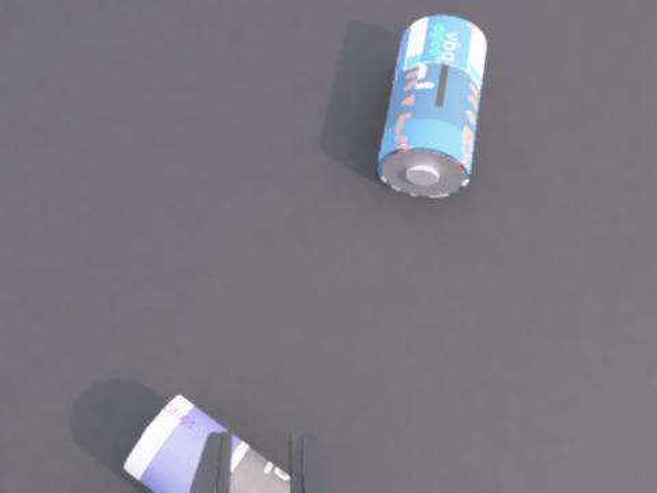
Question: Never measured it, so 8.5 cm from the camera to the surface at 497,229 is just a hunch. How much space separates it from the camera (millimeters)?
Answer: 268

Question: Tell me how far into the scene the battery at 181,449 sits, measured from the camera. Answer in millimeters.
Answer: 188

